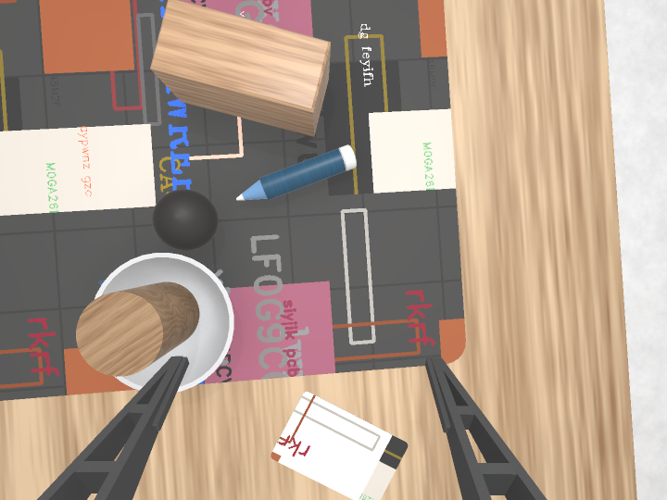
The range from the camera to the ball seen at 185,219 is 8 in.
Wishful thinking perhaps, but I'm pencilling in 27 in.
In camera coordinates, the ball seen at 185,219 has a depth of 8 in.
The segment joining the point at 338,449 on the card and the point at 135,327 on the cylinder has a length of 6 in.
